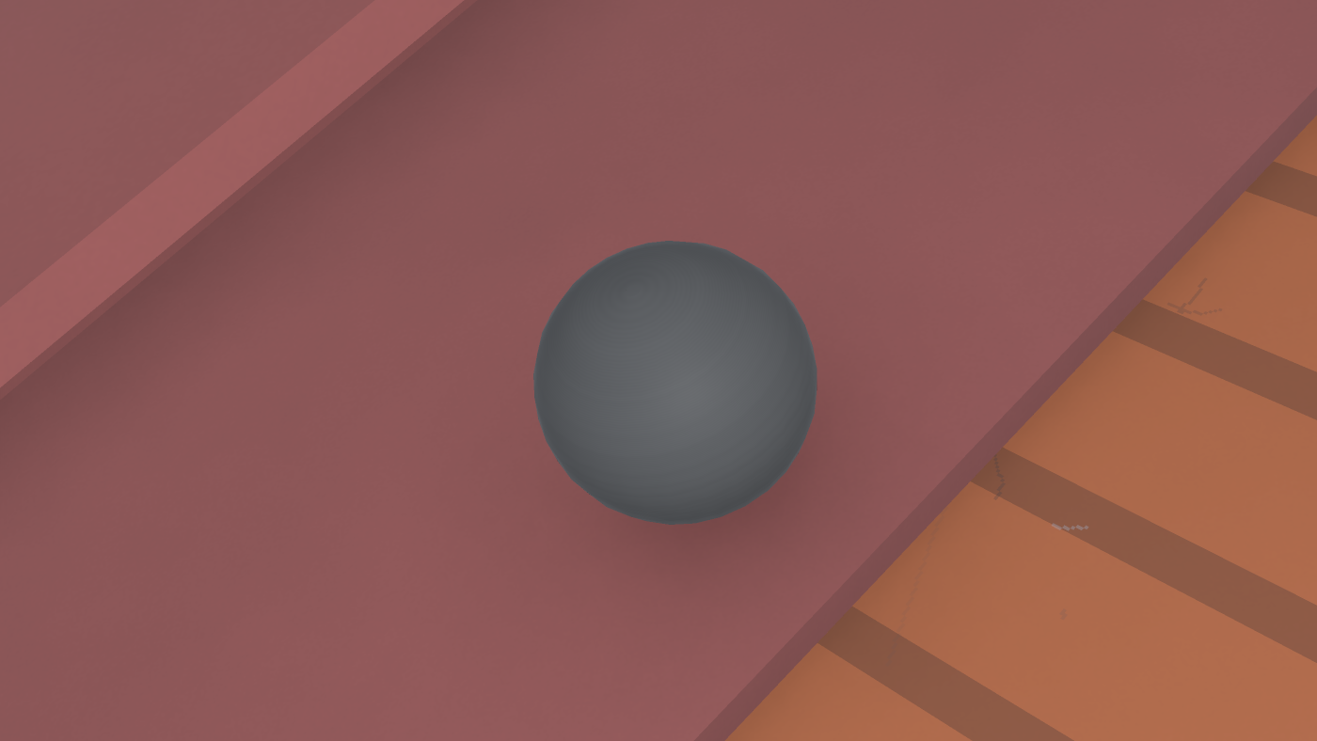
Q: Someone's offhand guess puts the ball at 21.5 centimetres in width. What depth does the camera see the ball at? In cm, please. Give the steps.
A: Real size ~ 4.3 cm
Edges: (575, 282), (775, 482)
Apparent size = sqrt((775 - 575)**2 + (482 - 282)**2) = 283 px
Focal length ~ 1790 px
Depth = focal length * real size / apparent size = 1790 * 4.3 / 283 = 27.2 cm
